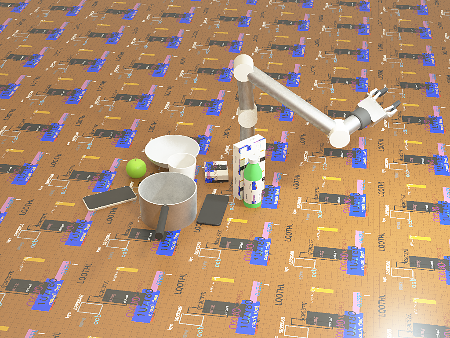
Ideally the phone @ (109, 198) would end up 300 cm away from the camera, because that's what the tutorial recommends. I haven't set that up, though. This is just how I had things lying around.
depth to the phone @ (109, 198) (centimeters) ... 242
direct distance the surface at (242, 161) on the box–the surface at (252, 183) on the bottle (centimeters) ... 7
